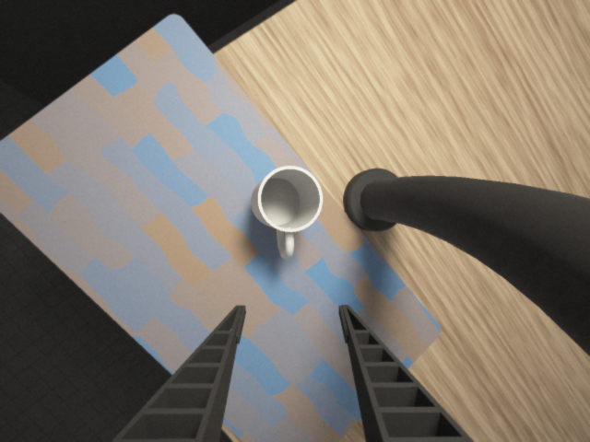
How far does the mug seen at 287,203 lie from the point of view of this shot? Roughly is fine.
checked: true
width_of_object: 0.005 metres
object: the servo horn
0.45 metres.
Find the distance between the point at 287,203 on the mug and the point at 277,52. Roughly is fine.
0.21 metres.
